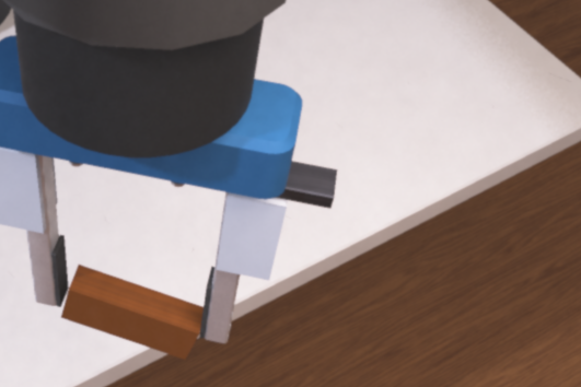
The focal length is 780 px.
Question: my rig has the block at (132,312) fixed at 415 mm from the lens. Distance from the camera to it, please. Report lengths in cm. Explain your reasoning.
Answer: Depth = 41.5 cm (your figure)
No estimate is needed, so the answer is 41.5 cm.
